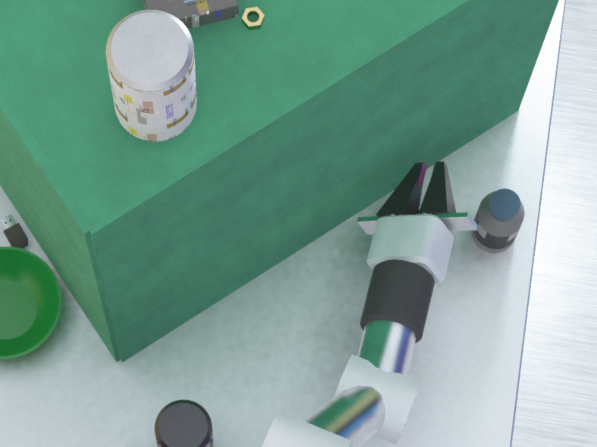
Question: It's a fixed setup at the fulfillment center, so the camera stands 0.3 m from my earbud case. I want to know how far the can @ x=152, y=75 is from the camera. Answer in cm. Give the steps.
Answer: True span ≈ 6.5 cm
Opposite edges: (109, 78), (195, 73)
Apparent span = sqrt((195 - 109)^2 + (78 - 73)^2) = 86 px
Focal length ≈ 2080 px
Depth = focal length * true span / apparent span = 2080 * 6.5 / 86 = 157.2 cm
